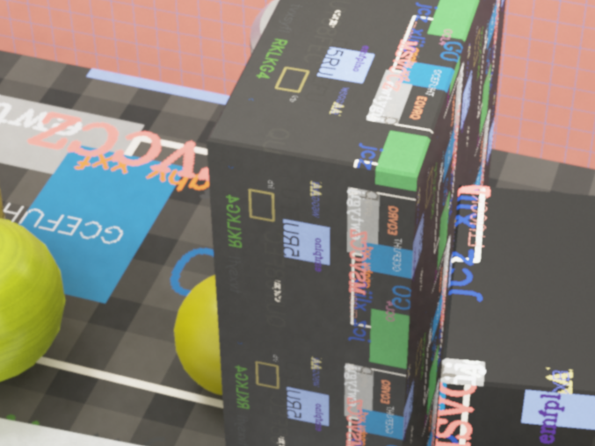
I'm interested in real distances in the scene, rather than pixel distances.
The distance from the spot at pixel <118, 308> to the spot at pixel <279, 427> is 18 cm.
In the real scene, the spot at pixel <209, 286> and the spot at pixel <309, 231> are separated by 18 cm, point to point.
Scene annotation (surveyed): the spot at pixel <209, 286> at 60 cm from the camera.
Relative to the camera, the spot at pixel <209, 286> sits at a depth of 60 cm.
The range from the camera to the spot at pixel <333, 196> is 42 cm.
